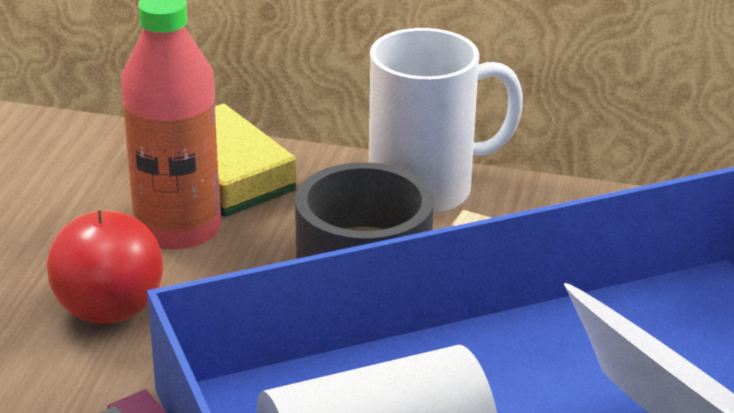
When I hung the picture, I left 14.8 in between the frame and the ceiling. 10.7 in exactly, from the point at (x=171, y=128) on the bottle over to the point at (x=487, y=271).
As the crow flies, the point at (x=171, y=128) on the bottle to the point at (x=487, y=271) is 10.7 in.
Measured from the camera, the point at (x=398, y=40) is 51.8 in away.
